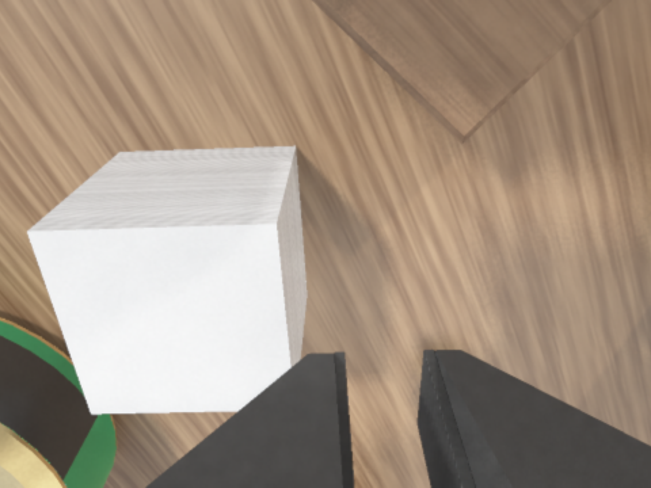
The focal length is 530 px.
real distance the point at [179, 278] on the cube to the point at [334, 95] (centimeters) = 5.2
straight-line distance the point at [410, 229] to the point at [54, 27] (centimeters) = 8.7
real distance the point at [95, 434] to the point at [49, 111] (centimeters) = 8.5
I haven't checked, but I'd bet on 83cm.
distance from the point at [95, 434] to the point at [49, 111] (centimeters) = 8.5
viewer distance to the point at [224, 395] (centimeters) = 10
